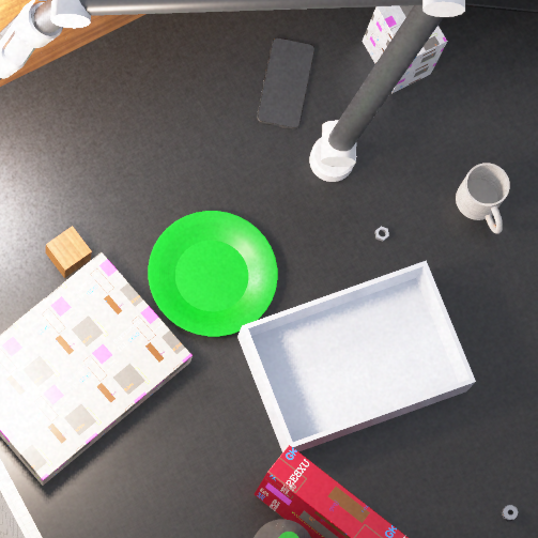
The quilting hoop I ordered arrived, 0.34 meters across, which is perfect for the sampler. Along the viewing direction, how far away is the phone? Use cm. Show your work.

Real size ≈ 6.7 cm
Edge pixels: (265, 79), (307, 87)
Apparent size = √((307 - 265)² + (87 - 79)²) = 43 px
Focal length ≈ 2370 px
Depth = focal length × real size / apparent size = 2370 × 6.7 / 43 = 369.3 cm
